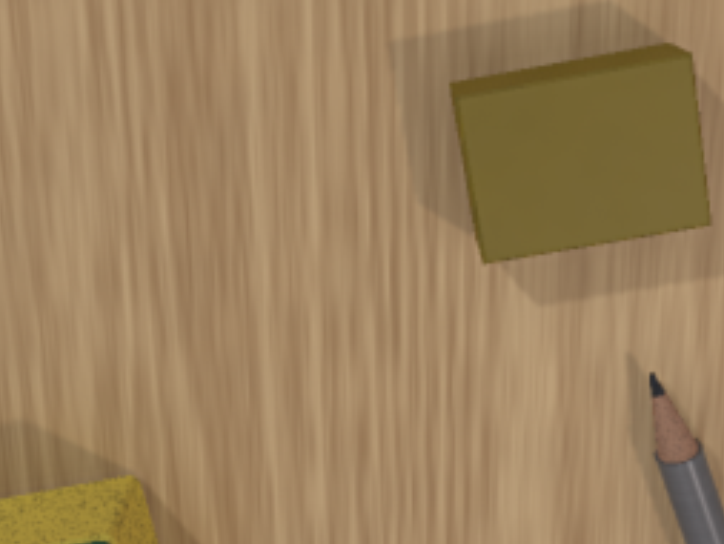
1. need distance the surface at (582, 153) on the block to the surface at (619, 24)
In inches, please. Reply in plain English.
The distance is about 1.6 in.
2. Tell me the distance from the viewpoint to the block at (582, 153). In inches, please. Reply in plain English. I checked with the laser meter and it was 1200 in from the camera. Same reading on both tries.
I think there's been a mix-up: it looks like 10.5 in, not 1200 in.
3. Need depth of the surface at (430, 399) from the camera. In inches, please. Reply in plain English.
12.4 in or so.
